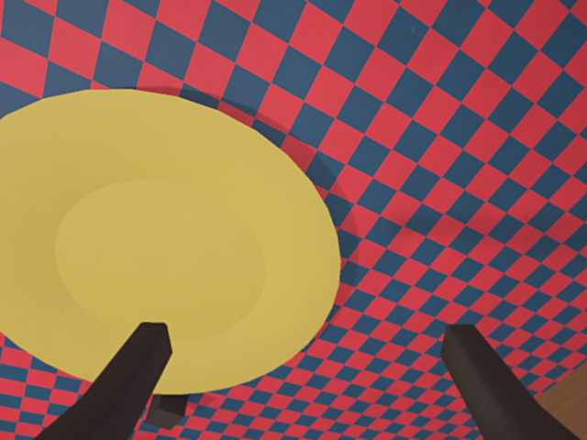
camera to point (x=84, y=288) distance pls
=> 23.4 cm
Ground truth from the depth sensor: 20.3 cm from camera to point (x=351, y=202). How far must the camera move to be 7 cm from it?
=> 13.3 cm
